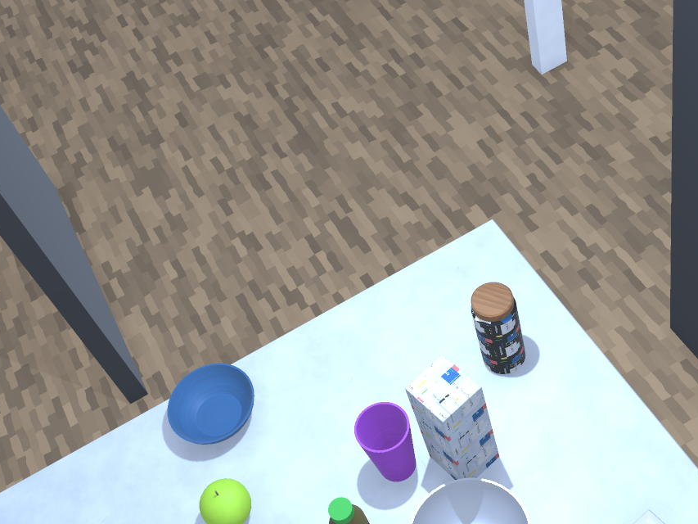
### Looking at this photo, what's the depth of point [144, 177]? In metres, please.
2.85 metres

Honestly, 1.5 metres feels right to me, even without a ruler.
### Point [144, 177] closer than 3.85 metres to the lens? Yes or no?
yes

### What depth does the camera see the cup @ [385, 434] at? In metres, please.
1.48 metres

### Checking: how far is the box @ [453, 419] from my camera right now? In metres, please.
1.32 metres

